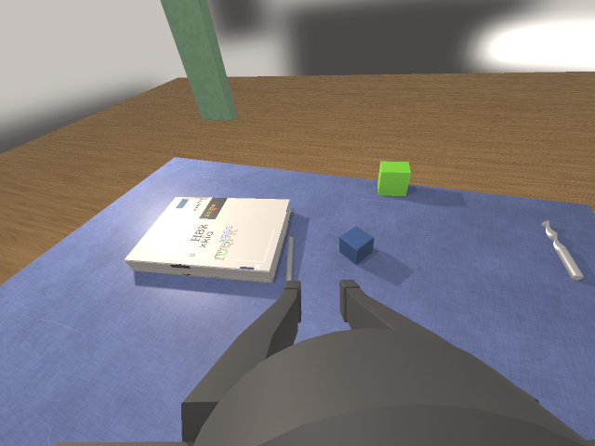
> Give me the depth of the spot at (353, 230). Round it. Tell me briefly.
Somewhere near 33 centimeters.
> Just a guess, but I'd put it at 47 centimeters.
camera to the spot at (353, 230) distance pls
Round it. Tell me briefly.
About 33 centimeters from the camera.
